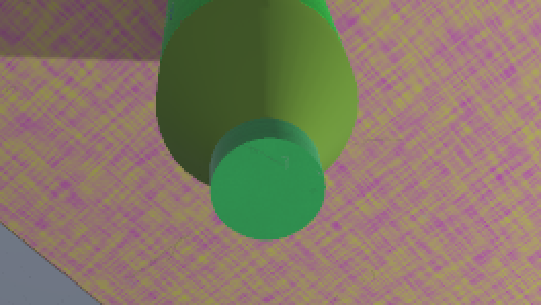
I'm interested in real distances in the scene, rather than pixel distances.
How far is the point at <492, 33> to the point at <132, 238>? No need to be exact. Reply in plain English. The vector from the point at <492, 33> to the point at <132, 238> has a length of 8 inches.
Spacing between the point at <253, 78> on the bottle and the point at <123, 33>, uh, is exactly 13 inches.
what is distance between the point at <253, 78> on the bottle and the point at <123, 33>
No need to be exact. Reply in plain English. Going straight from the point at <253, 78> on the bottle to the point at <123, 33> covers 13 inches.
